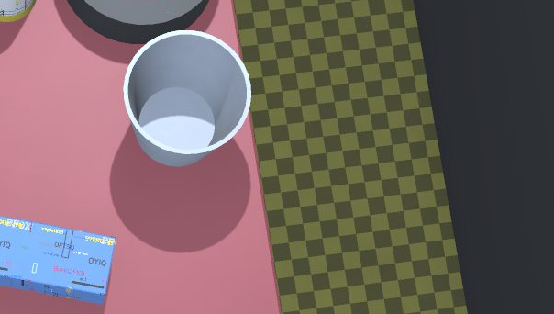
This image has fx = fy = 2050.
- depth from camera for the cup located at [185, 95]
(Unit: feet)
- 4.8 feet.
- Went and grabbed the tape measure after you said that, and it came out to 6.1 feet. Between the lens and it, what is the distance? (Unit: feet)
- 6.1 feet.
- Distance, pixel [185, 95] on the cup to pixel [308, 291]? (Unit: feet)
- 3.2 feet.
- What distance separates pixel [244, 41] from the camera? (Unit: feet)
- 9.4 feet.
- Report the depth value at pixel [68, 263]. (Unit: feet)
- 5.8 feet.
